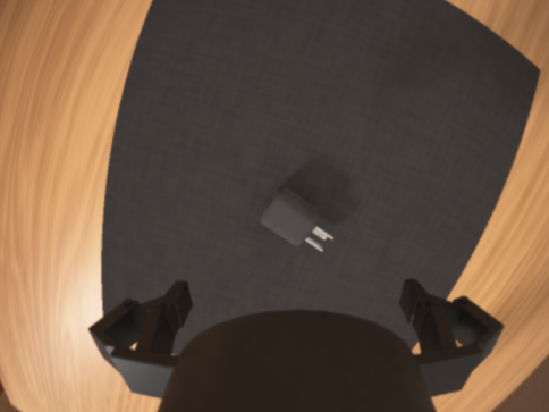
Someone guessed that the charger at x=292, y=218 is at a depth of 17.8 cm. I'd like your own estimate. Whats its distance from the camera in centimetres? 20.9
